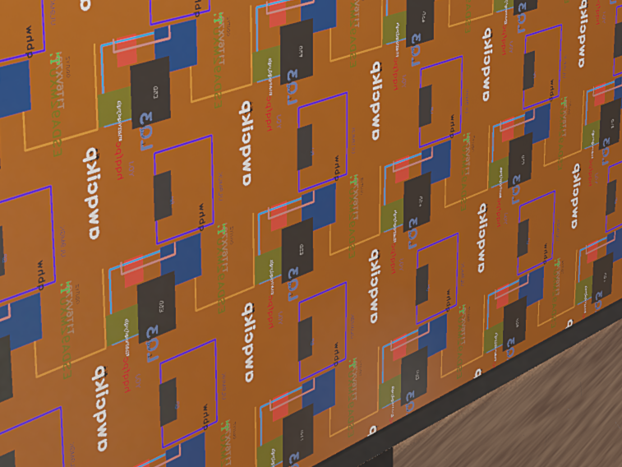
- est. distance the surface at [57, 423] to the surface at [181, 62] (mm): 123
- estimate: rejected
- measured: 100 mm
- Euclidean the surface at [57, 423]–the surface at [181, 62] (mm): 100
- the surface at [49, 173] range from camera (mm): 467
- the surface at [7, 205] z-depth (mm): 458
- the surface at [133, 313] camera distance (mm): 502
